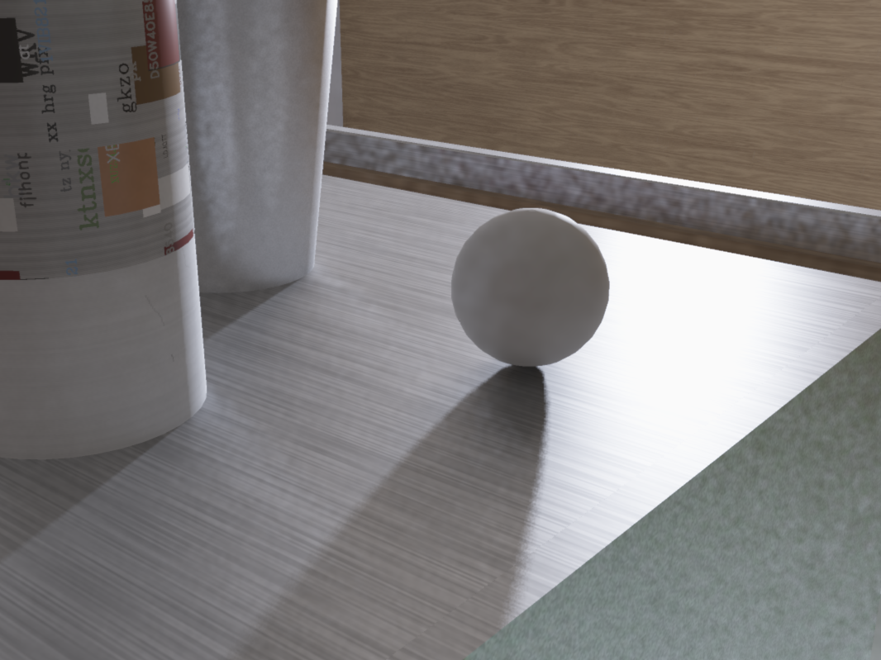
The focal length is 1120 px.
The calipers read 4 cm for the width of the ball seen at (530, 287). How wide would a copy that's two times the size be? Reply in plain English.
That comes to 8 cm.

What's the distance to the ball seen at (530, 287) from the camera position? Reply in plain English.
27 cm from the camera.

